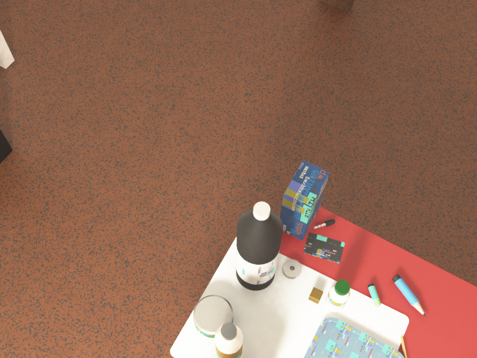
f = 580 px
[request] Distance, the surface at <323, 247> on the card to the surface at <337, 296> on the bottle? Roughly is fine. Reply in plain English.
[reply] I get 17cm.
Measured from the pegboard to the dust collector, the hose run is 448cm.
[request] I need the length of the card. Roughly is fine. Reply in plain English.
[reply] That's around 8cm.
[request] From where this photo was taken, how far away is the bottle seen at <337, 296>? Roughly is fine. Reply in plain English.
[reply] Depth: 119cm.
